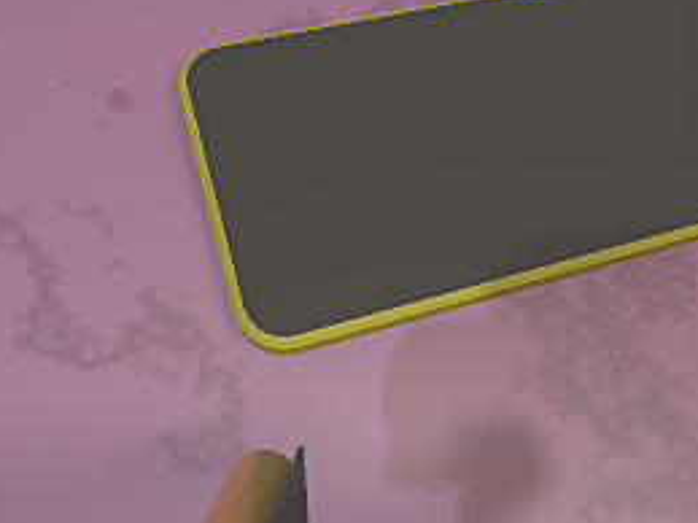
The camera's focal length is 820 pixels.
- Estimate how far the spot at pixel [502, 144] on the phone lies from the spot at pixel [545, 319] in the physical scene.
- ~4.1 cm.
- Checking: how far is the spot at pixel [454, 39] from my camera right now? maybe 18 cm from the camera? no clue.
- ~19.3 cm.
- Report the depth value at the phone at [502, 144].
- ~18.3 cm.
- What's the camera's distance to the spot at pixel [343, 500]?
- ~16.4 cm.
